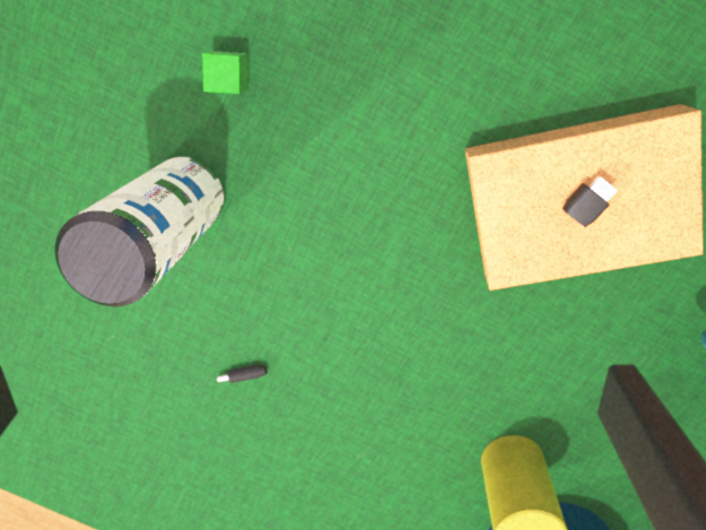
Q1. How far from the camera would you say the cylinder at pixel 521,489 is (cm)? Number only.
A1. 42.9

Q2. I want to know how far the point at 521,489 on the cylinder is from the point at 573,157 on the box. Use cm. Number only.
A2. 23.6

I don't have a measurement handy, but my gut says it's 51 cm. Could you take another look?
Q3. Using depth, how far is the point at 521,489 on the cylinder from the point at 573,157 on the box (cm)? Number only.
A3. 23.6

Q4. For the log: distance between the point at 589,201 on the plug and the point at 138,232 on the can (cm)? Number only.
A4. 26.1

